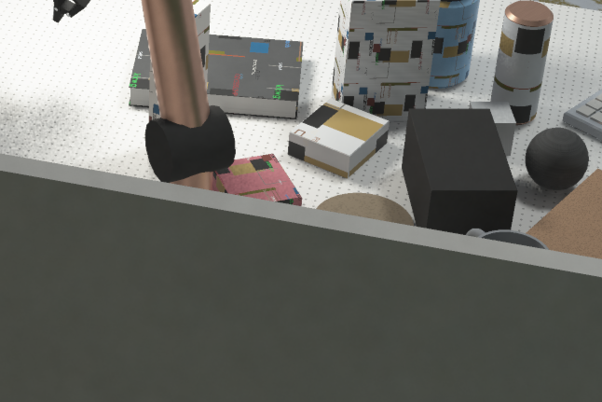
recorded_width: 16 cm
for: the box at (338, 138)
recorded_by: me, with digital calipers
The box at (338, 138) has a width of 16 cm.
